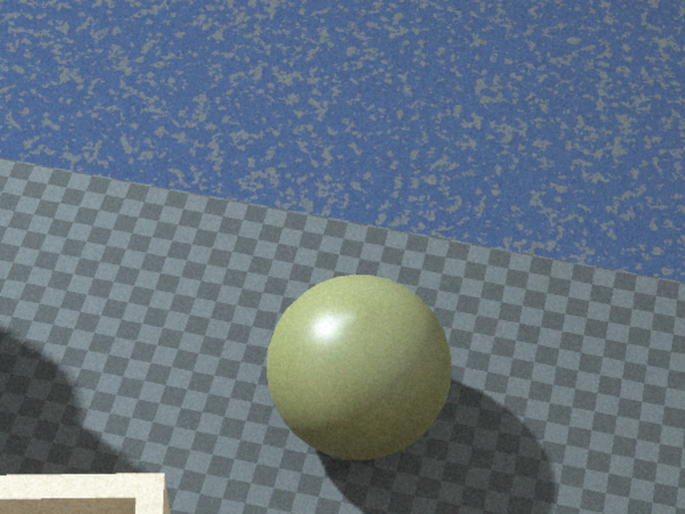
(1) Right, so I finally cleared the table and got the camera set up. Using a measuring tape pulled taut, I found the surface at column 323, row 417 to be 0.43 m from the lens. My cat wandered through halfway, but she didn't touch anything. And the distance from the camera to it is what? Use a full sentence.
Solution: Measured from the camera, the surface at column 323, row 417 is 0.43 m away.
